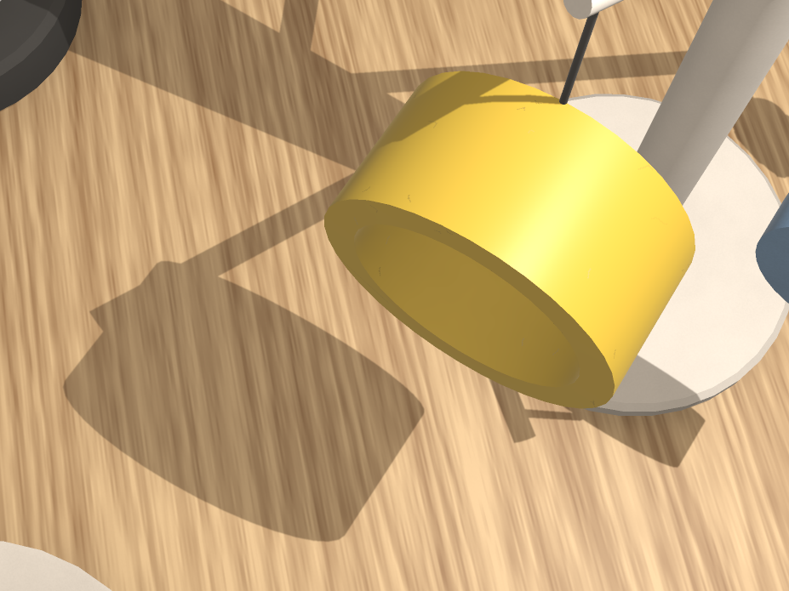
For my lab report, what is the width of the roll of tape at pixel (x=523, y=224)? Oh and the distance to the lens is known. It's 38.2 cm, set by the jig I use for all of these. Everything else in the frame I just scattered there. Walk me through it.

Depth: about 38.2 cm (given)
Endpoints: (377, 141), (654, 325)
Size in pixels = sqrt((654 - 377)^2 + (325 - 141)^2) = 333 px
Focal length: about 1200 px
Actual size = depth * size in pixels / focal length = 38.2 * 333 / 1200 = 10.6 cm
